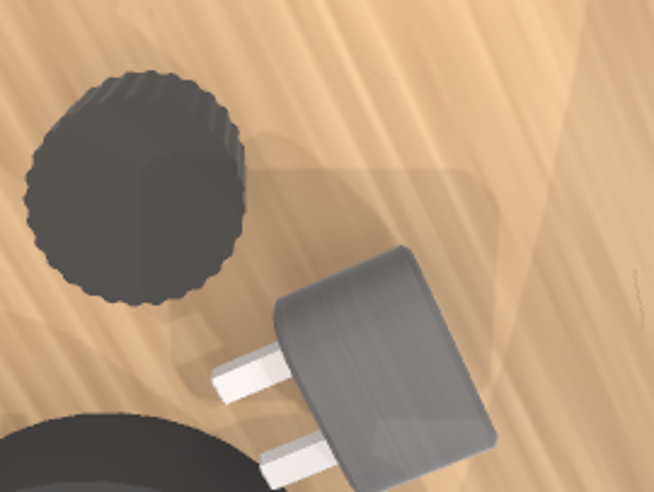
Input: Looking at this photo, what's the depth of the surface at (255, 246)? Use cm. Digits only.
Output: 17.8
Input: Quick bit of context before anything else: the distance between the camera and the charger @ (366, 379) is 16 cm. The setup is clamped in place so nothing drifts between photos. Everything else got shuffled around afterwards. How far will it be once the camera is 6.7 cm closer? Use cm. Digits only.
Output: 9.3
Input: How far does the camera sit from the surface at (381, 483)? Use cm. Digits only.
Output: 16.9
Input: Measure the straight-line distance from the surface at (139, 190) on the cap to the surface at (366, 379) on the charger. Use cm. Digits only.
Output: 5.3
